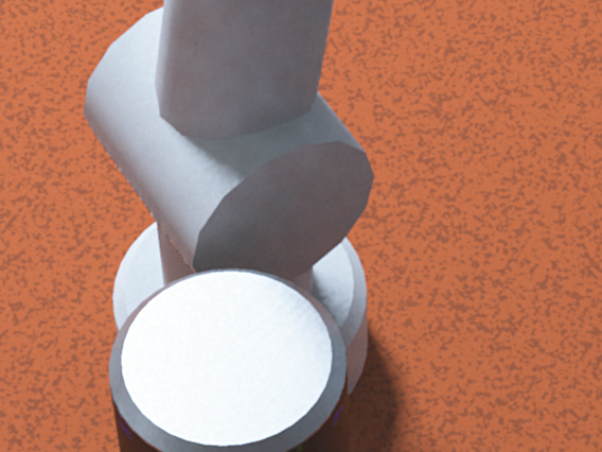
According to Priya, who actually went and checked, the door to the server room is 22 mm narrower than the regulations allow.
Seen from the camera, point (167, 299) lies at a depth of 818 mm.
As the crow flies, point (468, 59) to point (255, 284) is 231 mm.
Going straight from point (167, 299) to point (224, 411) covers 41 mm.
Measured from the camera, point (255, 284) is 820 mm away.
